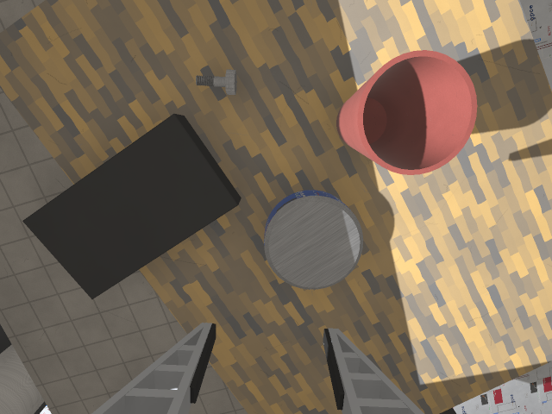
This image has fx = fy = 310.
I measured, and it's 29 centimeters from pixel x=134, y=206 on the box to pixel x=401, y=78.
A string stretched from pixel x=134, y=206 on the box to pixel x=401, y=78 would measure 29 centimeters.
